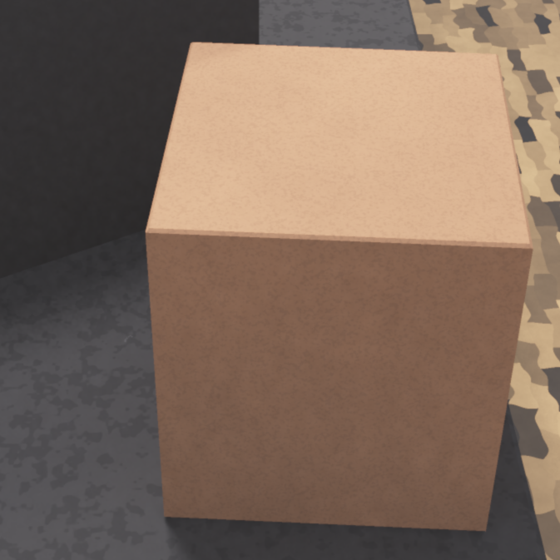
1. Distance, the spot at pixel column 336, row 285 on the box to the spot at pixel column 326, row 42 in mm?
Approximately 310 millimetres
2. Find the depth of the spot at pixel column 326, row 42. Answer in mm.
Approximately 590 millimetres
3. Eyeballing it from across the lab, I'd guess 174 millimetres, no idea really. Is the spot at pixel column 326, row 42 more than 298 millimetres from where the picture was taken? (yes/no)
Yes
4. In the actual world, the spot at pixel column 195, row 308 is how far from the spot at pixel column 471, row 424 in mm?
Approximately 79 millimetres
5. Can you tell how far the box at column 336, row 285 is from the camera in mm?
Approximately 301 millimetres
